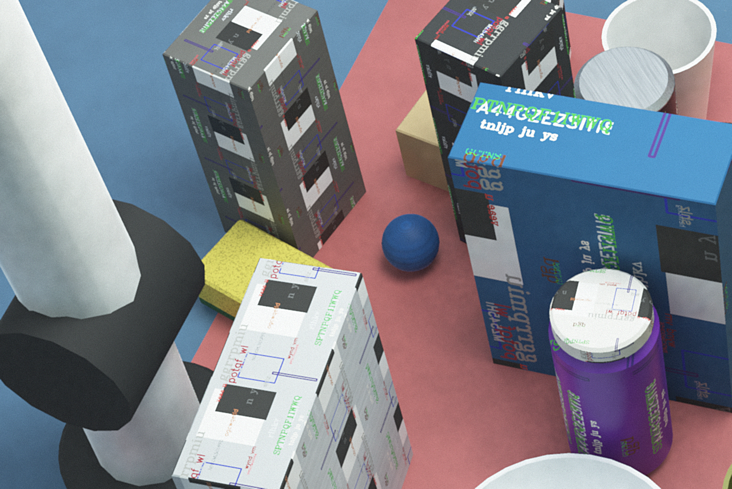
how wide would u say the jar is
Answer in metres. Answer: 0.07 m
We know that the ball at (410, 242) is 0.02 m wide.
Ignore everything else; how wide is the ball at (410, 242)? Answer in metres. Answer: 0.02 m
